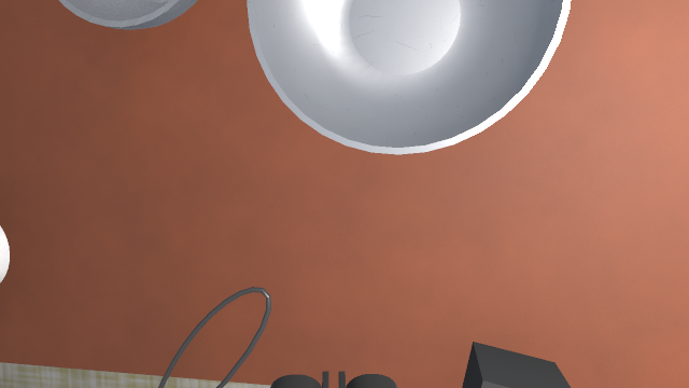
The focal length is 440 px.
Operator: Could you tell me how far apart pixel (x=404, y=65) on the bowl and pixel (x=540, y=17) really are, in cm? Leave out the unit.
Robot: 6.6
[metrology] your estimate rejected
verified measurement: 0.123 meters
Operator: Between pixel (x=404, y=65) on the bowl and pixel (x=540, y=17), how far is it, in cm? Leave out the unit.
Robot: 12.3
